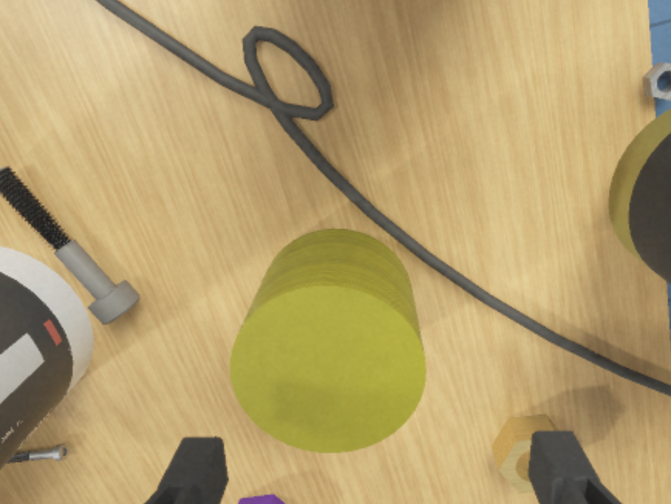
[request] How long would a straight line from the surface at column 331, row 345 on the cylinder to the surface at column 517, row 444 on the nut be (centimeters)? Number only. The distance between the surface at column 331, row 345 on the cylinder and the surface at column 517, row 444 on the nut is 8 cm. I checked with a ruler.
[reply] 8
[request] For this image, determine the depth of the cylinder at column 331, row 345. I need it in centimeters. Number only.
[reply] 12
